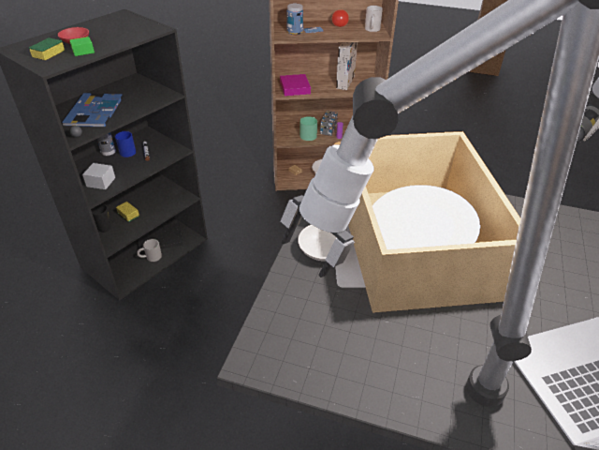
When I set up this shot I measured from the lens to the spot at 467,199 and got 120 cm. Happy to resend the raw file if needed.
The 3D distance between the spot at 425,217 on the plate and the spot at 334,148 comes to 57.1 cm.
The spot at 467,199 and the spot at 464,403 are 50 cm apart.
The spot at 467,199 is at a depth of 120 cm.
